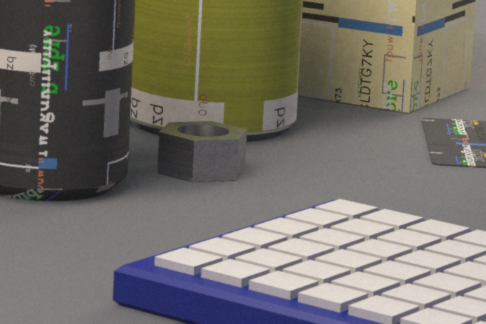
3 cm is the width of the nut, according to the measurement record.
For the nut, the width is 3 cm.
